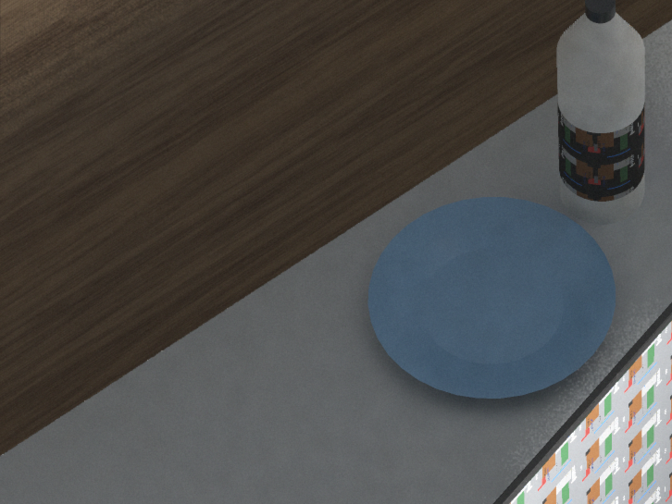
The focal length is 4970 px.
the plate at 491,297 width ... 0.25m
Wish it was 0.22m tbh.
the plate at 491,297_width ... 0.25m
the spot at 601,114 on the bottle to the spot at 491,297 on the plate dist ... 0.23m
